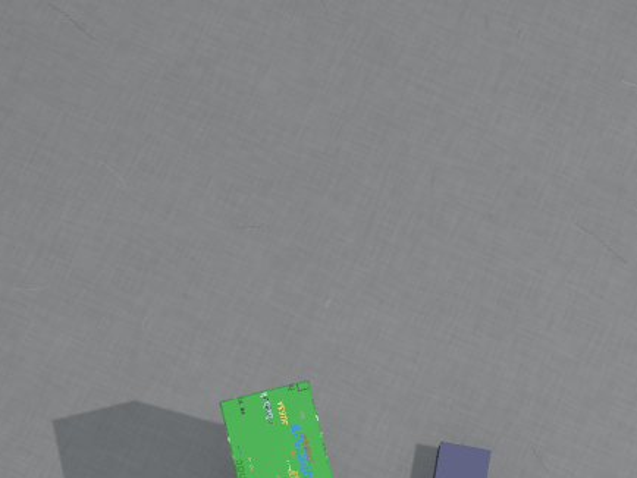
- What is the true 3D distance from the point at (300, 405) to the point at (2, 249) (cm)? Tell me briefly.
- 27 cm
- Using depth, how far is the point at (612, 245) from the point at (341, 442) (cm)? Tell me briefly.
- About 18 cm, straight-line.
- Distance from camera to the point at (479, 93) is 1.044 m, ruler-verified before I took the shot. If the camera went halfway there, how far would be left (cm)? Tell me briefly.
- Going by the figure you gave, it's 52.2 cm.
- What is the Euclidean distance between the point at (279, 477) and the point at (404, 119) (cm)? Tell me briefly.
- It comes to 31.7 cm.
